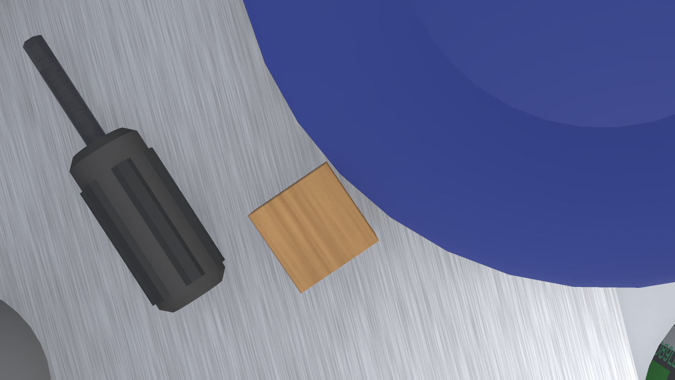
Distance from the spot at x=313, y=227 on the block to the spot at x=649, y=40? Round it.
Around 12 cm

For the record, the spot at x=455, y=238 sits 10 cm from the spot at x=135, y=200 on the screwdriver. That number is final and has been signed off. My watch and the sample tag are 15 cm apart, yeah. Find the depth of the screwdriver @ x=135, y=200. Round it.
Around 29 cm

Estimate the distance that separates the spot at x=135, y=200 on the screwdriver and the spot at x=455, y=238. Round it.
10 cm

